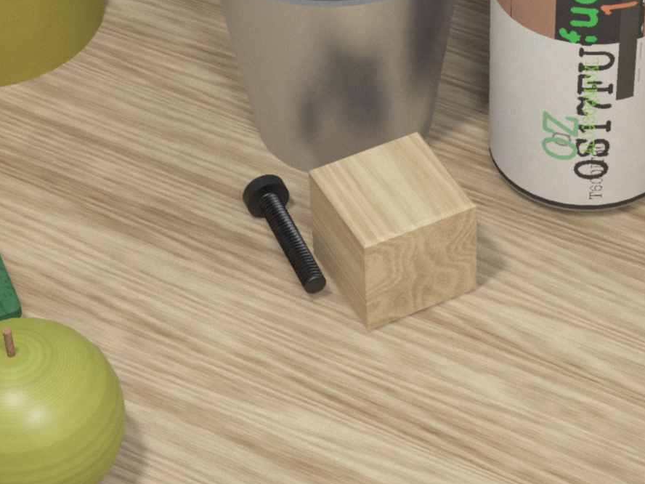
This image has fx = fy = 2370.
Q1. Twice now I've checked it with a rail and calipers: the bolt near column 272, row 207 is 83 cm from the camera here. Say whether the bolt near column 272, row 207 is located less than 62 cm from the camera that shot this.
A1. no

